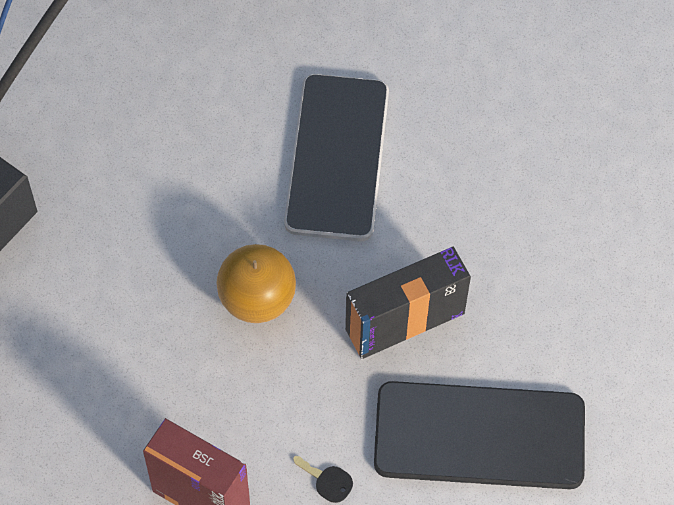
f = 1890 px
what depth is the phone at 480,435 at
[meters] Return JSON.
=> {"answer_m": 1.4}
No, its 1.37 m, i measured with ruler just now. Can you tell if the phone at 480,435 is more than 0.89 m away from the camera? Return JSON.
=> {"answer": true}
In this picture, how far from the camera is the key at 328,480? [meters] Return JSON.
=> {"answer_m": 1.36}
